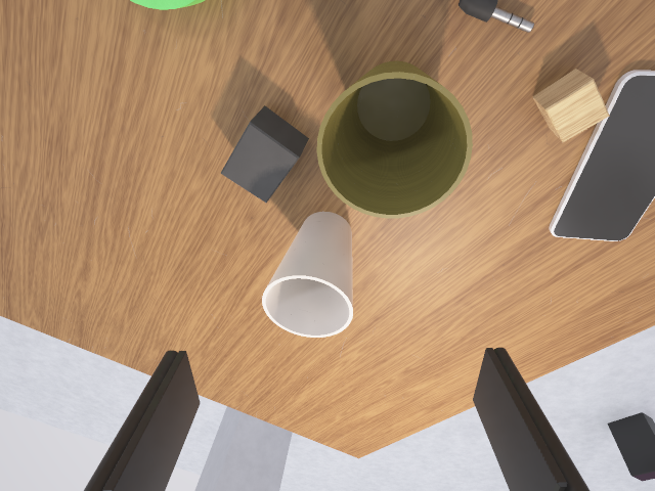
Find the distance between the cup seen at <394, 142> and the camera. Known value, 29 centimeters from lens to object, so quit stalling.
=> 29 centimeters
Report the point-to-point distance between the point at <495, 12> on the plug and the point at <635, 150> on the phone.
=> 15.7 centimeters
